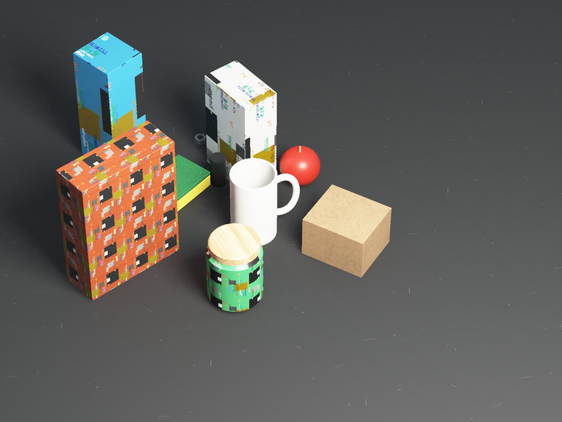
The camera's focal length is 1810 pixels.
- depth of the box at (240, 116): 2.64 m.
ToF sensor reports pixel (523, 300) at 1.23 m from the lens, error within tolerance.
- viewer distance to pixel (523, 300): 1.23 m.
